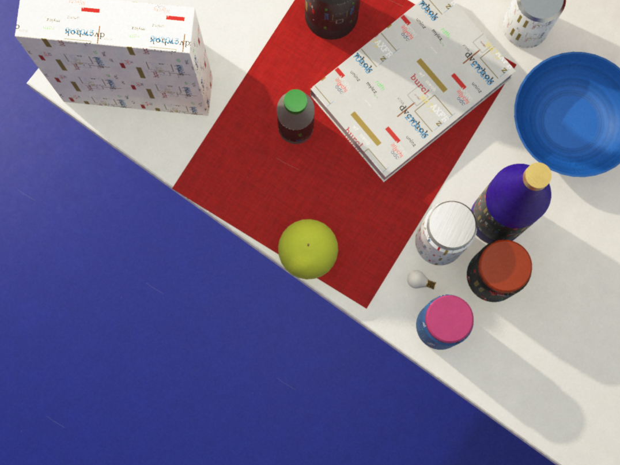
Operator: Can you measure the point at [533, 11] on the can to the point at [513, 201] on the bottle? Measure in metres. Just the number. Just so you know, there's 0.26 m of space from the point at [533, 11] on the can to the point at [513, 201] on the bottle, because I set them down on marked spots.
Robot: 0.26
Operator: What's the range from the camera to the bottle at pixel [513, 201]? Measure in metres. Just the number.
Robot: 1.31
